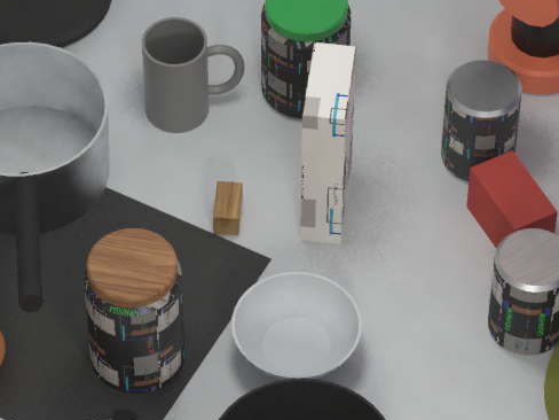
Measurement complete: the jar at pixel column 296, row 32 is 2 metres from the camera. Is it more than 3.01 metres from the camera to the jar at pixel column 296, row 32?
No
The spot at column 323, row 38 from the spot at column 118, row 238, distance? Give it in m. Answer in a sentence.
Between the spot at column 323, row 38 and the spot at column 118, row 238, the distance is 0.25 metres.
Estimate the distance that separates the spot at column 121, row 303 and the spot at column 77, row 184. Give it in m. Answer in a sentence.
The segment joining the spot at column 121, row 303 and the spot at column 77, row 184 has a length of 0.17 metres.
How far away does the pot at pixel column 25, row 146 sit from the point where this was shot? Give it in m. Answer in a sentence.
In camera coordinates, the pot at pixel column 25, row 146 has a depth of 2.05 metres.
